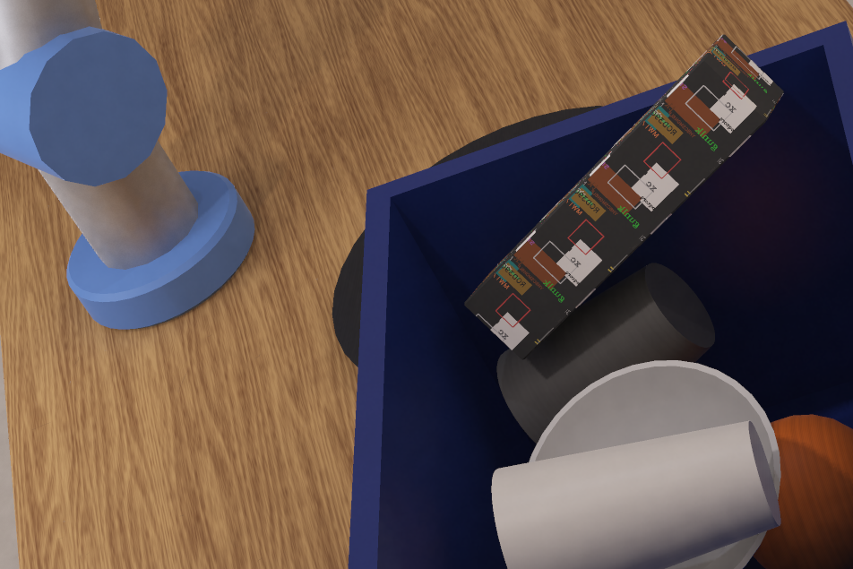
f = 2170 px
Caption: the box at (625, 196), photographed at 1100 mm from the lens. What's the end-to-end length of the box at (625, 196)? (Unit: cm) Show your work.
Distance from the camera = 110.0 cm (from the question)
Endpoints: (494, 333), (755, 66)
Size in pixels = √((755 - 494)² + (333 - 66)²) = 373 px
Actual size = distance from the camera · size in pixels / focal length = 110.0 · 373 / 2170 = 18.9 cm
